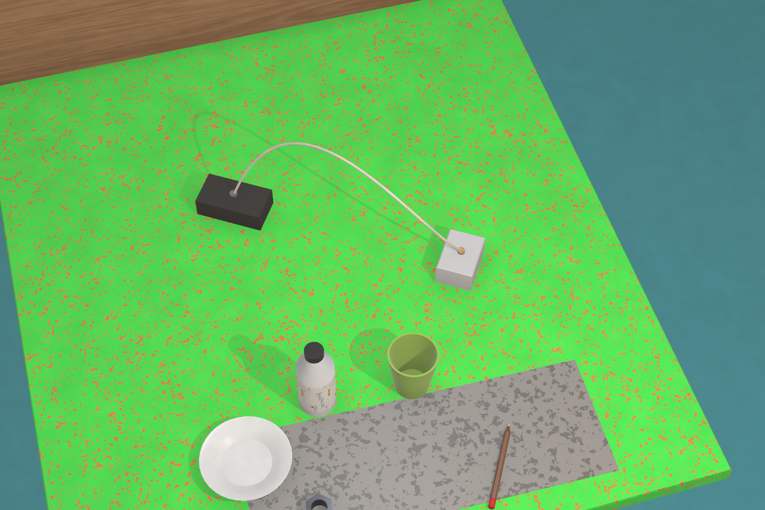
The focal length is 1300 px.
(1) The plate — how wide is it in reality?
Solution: 0.14 metres
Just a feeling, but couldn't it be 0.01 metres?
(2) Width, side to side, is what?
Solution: 0.14 metres
